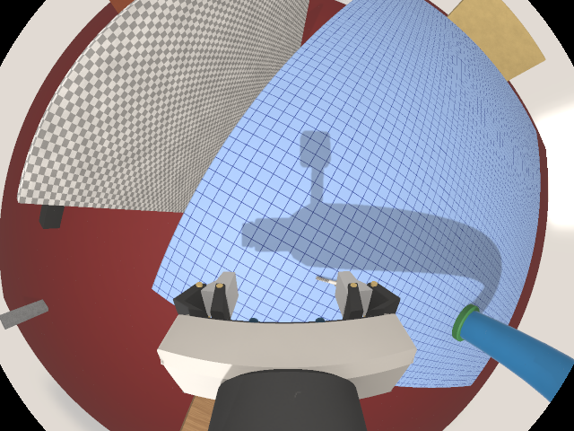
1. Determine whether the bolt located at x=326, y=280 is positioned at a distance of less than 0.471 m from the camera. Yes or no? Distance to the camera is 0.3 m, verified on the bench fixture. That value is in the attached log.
yes
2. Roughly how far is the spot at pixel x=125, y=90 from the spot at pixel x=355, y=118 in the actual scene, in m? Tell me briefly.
Straight line: 0.52 m.
